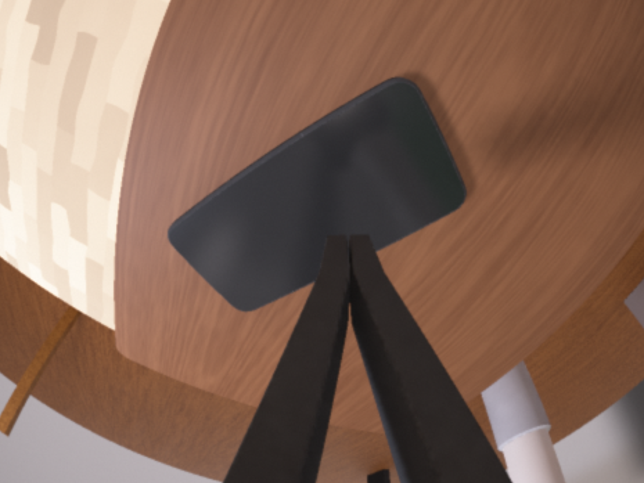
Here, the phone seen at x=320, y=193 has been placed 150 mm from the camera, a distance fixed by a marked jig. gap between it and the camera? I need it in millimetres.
150 mm.
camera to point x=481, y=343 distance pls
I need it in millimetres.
Roughly 227 mm.
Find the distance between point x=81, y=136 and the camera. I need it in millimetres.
Roughly 141 mm.
